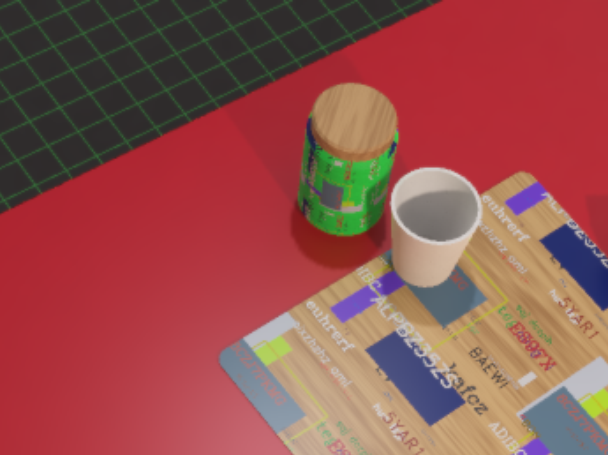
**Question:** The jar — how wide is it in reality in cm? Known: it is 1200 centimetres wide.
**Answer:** It looks closer to 7 centimetres, so I'd double-check that 1200 centimetres.

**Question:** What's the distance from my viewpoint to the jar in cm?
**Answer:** Approximately 127 centimetres.

